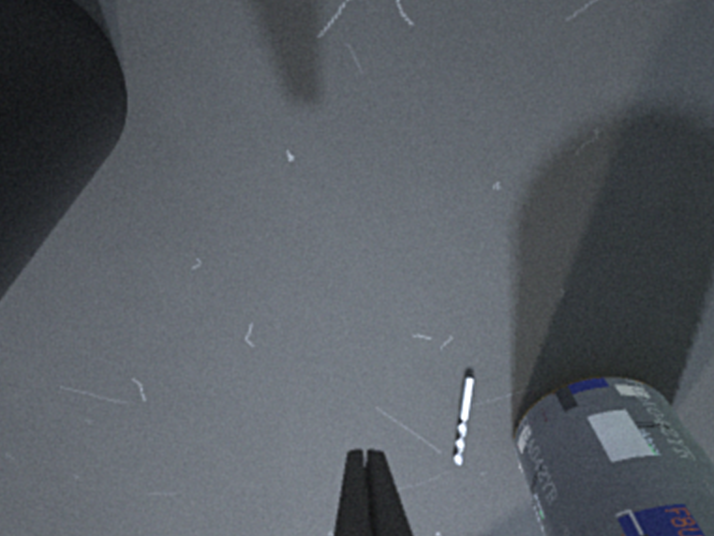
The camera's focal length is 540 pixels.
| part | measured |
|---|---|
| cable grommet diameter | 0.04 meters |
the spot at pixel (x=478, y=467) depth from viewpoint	0.26 meters.
